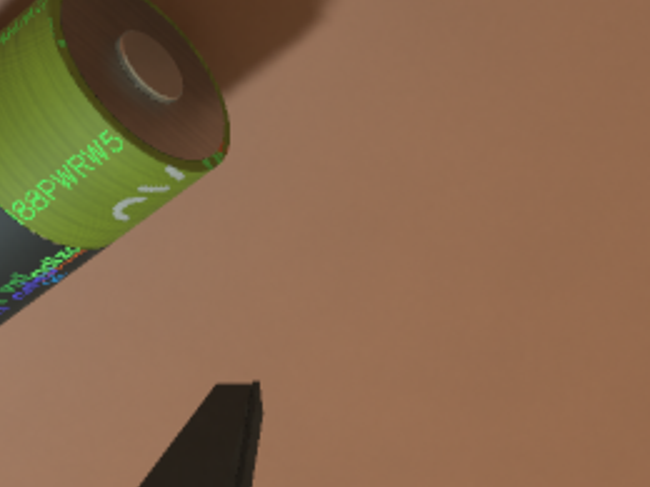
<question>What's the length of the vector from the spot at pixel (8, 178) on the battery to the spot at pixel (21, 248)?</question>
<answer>1.2 centimeters</answer>
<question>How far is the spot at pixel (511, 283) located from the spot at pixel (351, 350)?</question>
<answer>3.4 centimeters</answer>
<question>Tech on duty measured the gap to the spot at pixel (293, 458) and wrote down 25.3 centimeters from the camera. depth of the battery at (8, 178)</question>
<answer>16.5 centimeters</answer>
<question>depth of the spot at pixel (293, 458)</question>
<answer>25.3 centimeters</answer>
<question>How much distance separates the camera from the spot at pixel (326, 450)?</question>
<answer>25.1 centimeters</answer>
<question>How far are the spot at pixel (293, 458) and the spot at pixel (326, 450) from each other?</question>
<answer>0.7 centimeters</answer>
